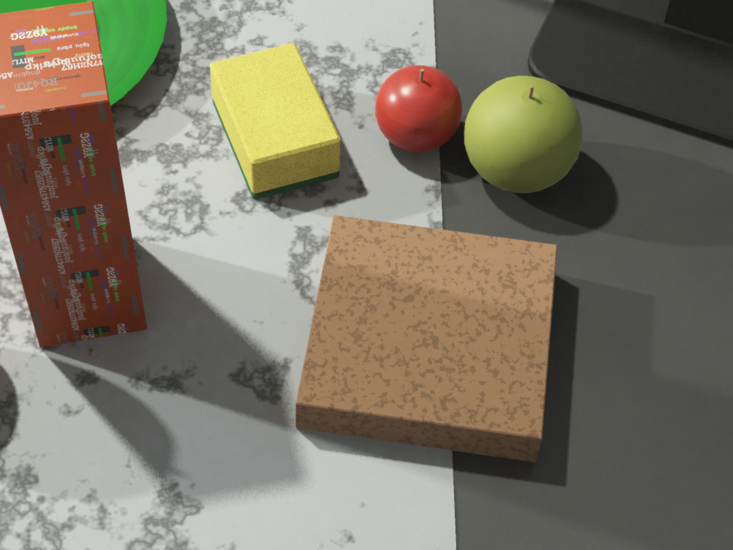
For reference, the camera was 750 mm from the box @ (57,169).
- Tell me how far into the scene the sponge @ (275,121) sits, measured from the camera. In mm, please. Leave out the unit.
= 941
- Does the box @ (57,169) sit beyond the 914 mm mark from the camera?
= No
